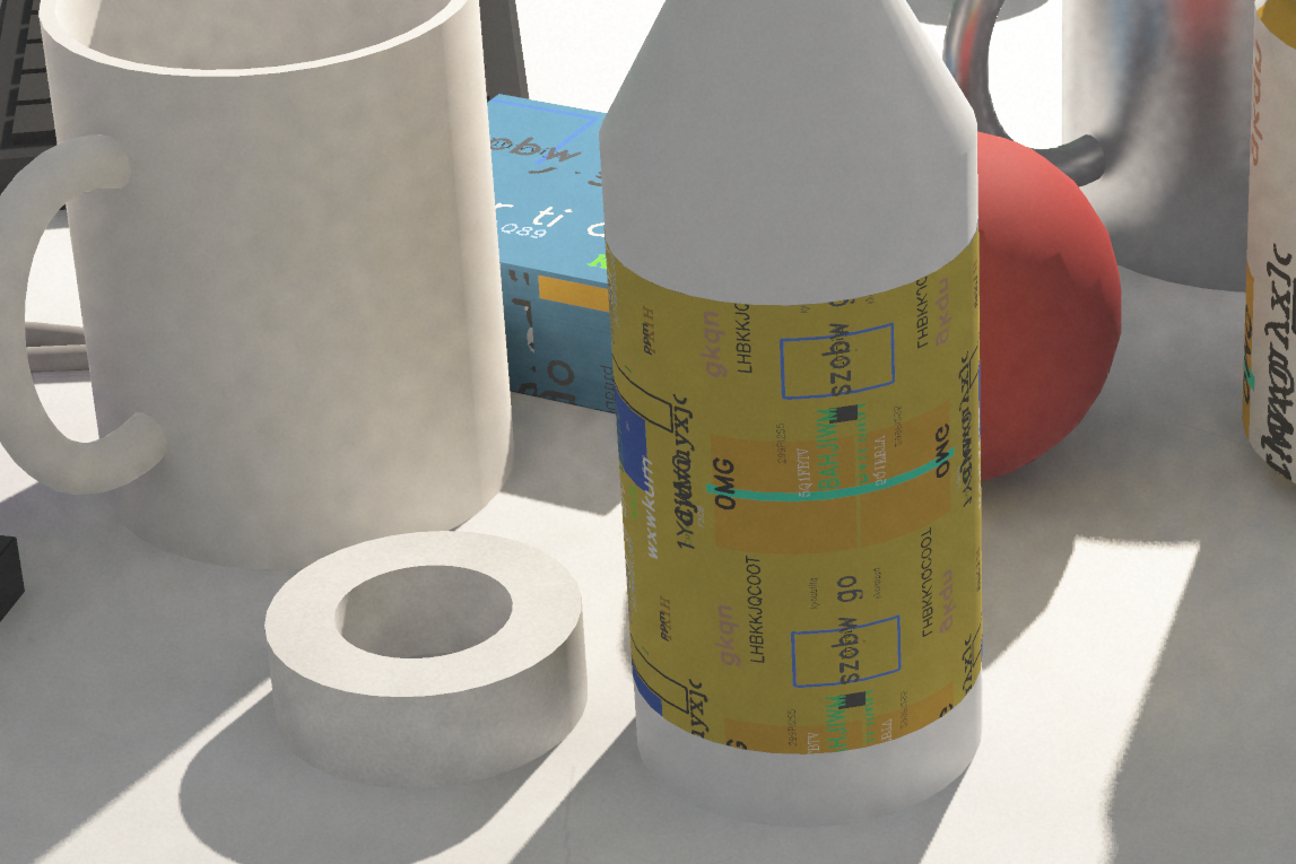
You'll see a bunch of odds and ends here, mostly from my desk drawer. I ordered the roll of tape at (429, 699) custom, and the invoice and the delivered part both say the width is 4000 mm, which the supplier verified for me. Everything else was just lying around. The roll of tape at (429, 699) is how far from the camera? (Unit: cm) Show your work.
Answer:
4000 mm can't be right, so I'll go by the picture.
Real size ≈ 5.6 cm
Edges: (270, 670), (584, 648)
Apparent size = sqrt((584 - 270)^2 + (670 - 648)^2) = 315 px
Focal length ≈ 3720 px
Distance from the camera = focal length * real size / apparent size = 3720 * 5.6 / 315 = 66.1 cm
